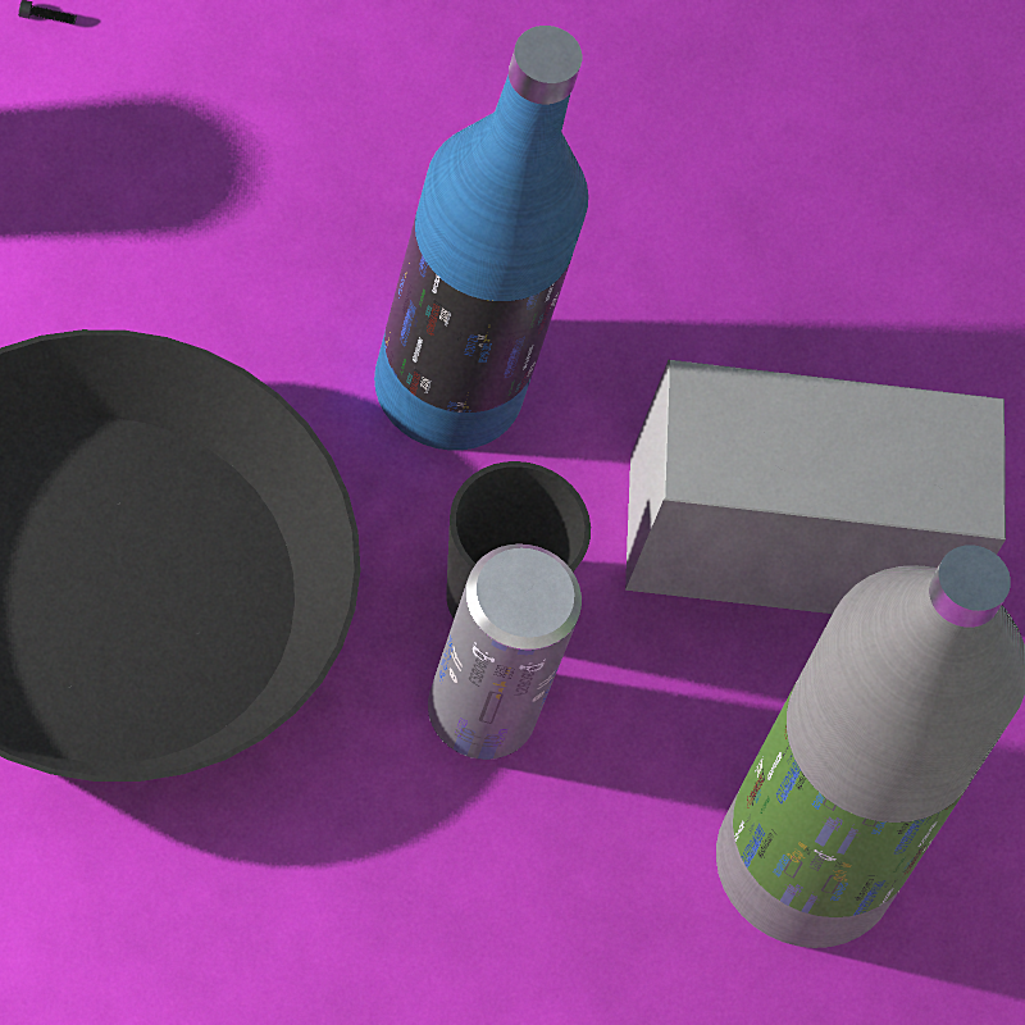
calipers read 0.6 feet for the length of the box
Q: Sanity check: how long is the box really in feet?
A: 0.6
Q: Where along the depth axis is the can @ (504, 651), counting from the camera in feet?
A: 6
